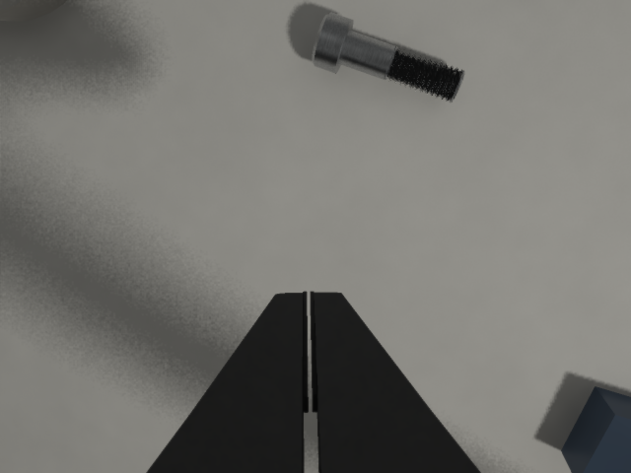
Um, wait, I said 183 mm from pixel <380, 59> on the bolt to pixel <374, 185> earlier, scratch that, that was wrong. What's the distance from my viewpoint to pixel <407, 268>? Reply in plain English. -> The camera is separated from pixel <407, 268> by 258 mm.
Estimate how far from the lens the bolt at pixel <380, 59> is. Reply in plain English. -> In camera coordinates, the bolt at pixel <380, 59> has a depth of 211 mm.
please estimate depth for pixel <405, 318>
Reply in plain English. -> Along the camera's viewing axis, pixel <405, 318> is 267 mm out.
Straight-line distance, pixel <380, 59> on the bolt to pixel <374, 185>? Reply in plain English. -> A string stretched from pixel <380, 59> on the bolt to pixel <374, 185> would measure 65 mm.
